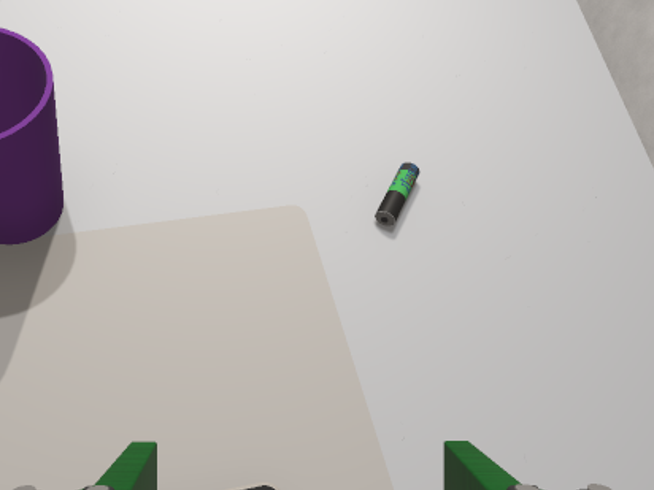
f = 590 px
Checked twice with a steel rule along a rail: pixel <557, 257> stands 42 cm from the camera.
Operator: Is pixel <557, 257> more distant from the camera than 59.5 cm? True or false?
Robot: False.
